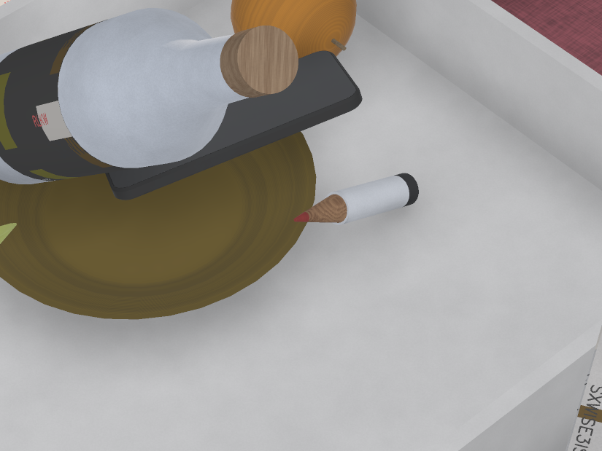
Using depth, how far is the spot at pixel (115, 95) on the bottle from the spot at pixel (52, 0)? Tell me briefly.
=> About 23.3cm apart.
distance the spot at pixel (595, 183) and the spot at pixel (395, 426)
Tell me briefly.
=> Estimated: 20.6cm.
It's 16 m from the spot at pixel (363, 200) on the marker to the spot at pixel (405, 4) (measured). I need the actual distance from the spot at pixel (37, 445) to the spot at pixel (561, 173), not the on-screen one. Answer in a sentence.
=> They're about 34cm apart.
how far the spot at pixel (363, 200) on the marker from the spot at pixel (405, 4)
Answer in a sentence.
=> 16 m can't be right. It looks like about 16cm.
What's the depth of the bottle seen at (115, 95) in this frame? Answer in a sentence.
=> It's about 92.7cm away.
